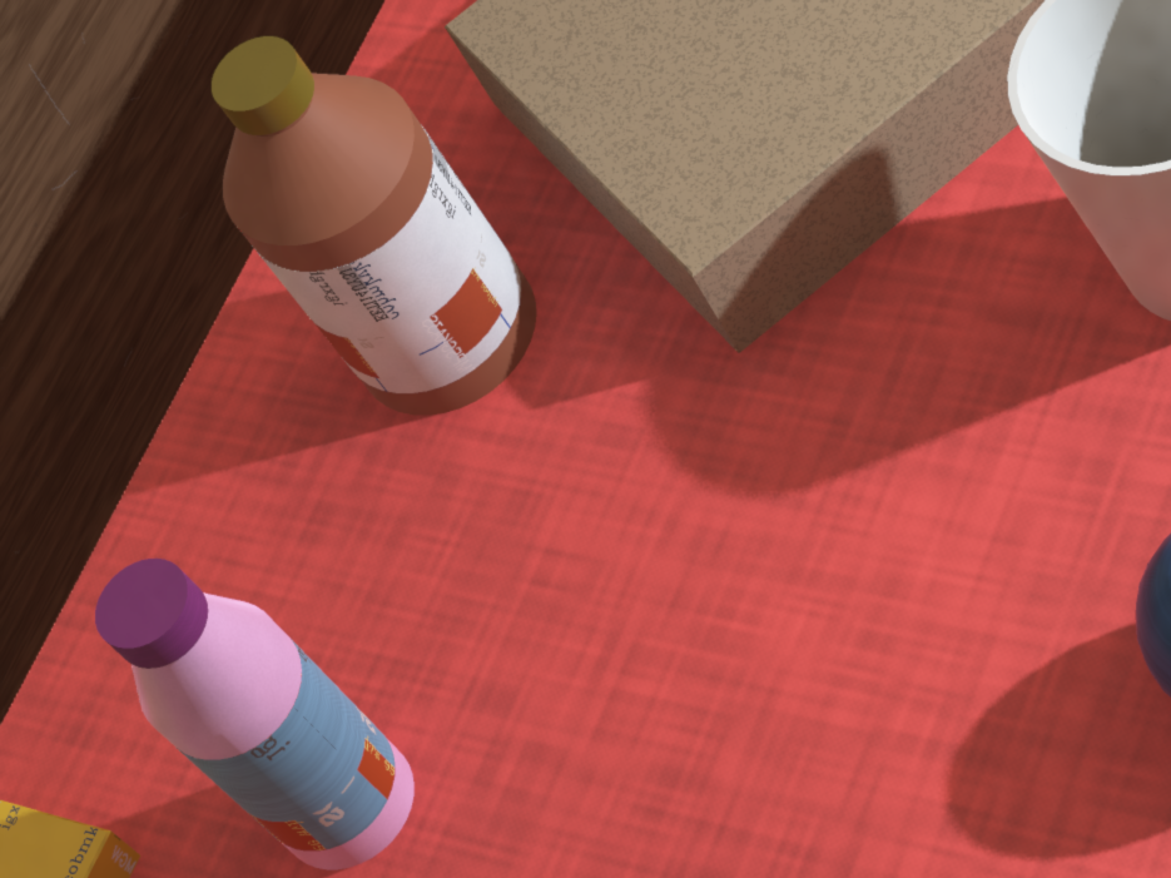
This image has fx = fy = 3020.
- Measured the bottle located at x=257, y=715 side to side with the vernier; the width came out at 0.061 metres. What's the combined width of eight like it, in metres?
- 0.488 metres
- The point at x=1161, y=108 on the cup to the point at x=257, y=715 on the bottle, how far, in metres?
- 0.457 metres
